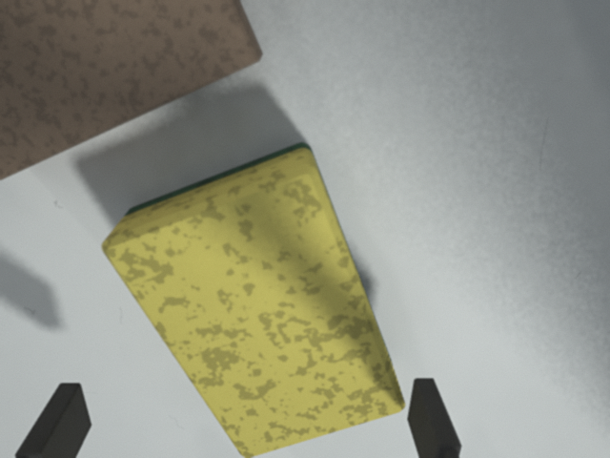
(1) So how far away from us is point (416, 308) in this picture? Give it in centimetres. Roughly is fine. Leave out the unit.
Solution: 16
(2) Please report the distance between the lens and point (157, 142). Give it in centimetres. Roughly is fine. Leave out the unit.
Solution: 13
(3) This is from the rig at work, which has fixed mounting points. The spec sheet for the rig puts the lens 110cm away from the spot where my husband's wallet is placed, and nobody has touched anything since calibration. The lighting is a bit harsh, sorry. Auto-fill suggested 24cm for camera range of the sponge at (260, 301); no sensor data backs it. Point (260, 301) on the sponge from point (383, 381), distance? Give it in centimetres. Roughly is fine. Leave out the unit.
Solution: 5
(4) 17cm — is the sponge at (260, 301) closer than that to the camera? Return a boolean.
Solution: True
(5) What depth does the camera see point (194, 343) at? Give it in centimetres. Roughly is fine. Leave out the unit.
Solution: 13
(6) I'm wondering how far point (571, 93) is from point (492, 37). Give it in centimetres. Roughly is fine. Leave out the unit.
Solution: 3
